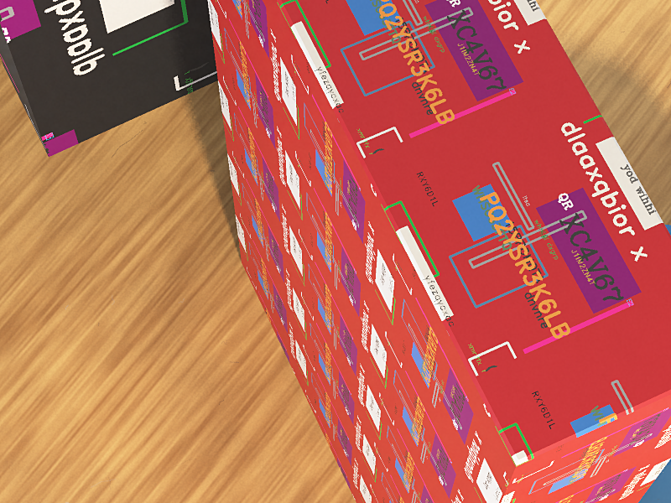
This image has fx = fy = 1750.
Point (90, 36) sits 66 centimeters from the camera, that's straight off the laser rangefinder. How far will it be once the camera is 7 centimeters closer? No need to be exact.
59 centimeters
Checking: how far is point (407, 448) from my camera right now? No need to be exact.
50 centimeters
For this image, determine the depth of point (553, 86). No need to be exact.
40 centimeters
